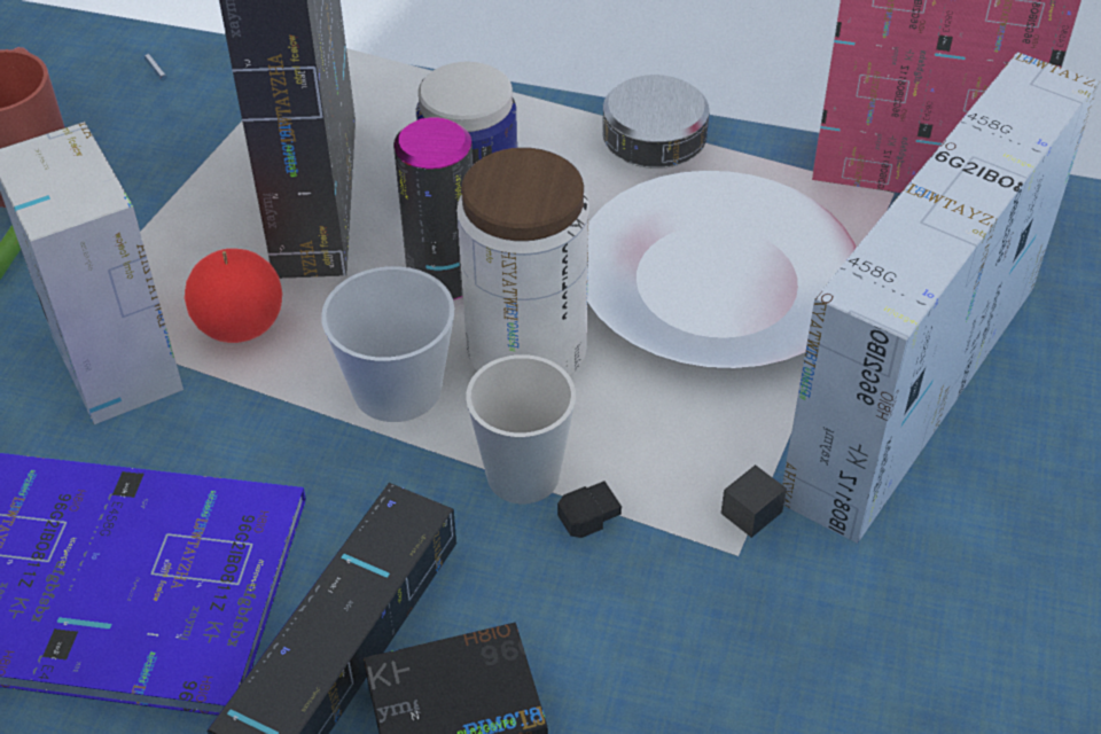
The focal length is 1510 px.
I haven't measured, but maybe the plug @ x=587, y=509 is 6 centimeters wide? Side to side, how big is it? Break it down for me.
Depth ≈ 96.0 cm
Edges: (561, 520), (616, 498)
Apparent span = √((616 − 561)² + (520 − 498)²) = 59 px
Physical span = depth × apparent span / focal length = 96.0 × 59 / 1510 = 3.8 cm
